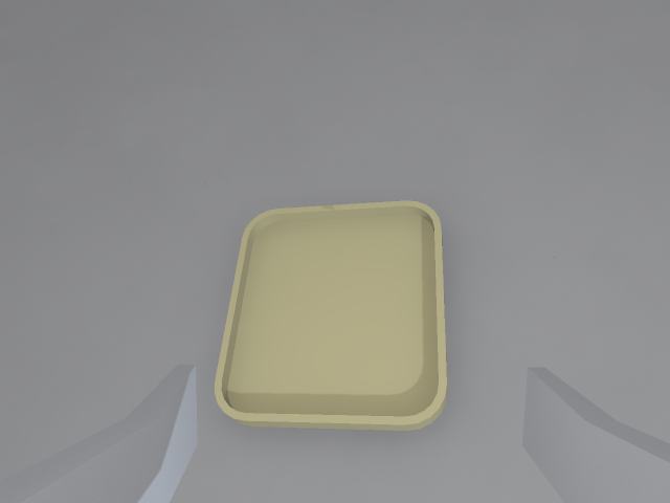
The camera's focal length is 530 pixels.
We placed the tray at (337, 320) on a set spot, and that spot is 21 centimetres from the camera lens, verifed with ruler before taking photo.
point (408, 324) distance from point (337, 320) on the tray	2.8 centimetres
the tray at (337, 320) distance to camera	21 centimetres
